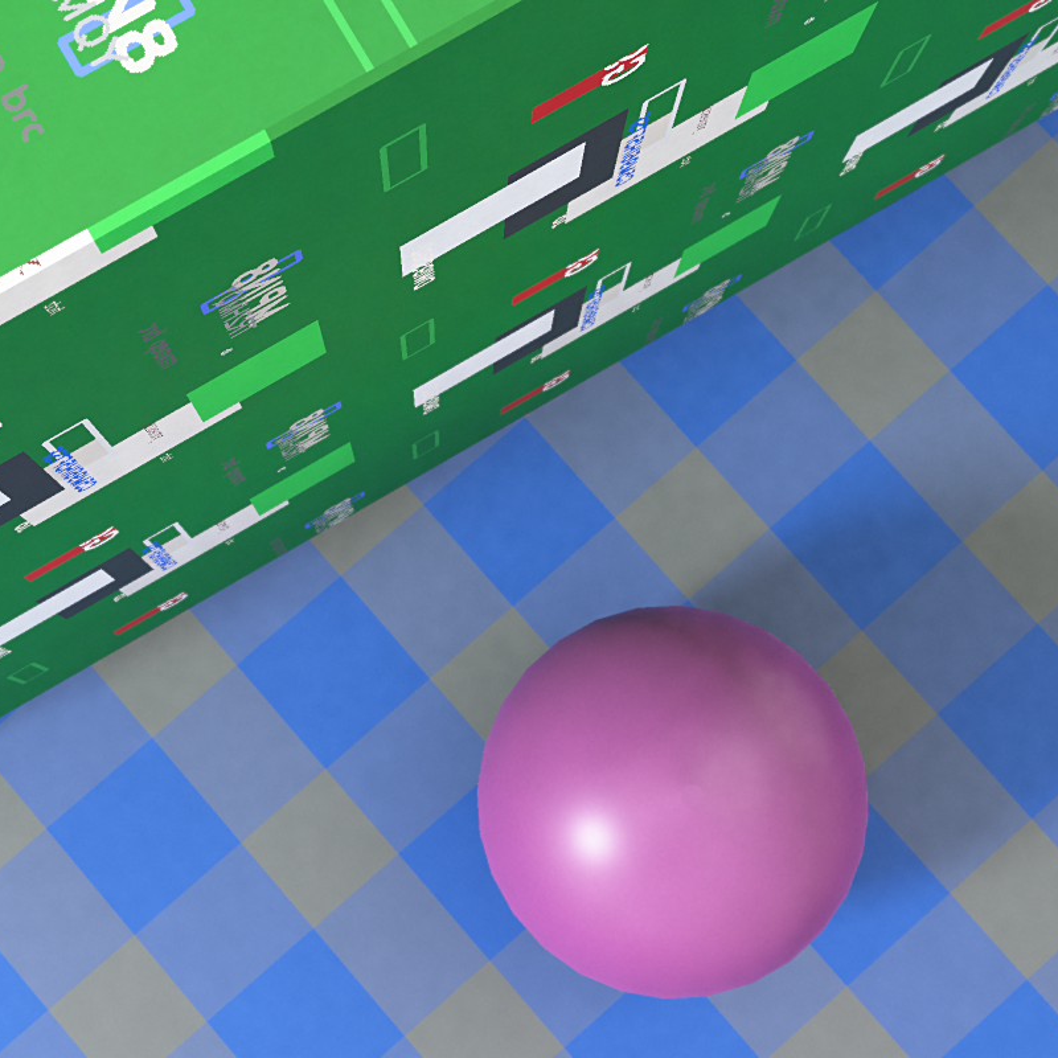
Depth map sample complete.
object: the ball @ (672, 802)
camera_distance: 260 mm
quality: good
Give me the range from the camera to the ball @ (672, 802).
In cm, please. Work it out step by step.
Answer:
Distance from the camera ≈ 26.0 cm (your figure)
There's nothing to calculate: the depth is 26.0 cm.
